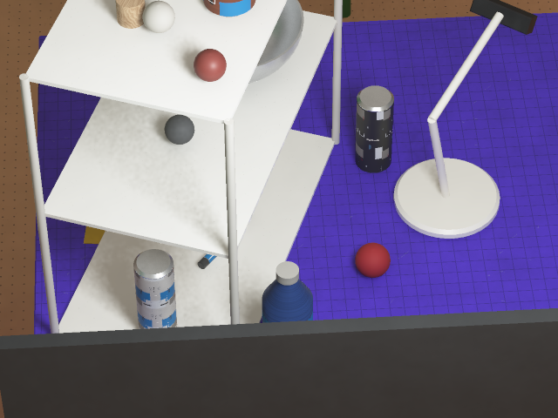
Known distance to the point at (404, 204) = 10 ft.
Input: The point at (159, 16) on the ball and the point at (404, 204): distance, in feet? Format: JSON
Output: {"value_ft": 1.9}
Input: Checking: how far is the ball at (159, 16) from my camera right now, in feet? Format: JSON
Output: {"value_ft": 8.5}
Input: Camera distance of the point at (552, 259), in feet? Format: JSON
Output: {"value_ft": 9.8}
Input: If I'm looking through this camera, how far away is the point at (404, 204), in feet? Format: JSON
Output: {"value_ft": 10}
